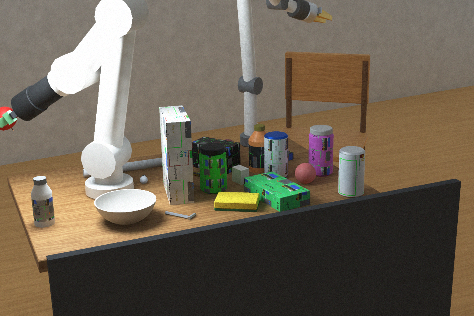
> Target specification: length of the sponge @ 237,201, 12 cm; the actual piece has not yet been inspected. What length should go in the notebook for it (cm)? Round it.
11 cm.
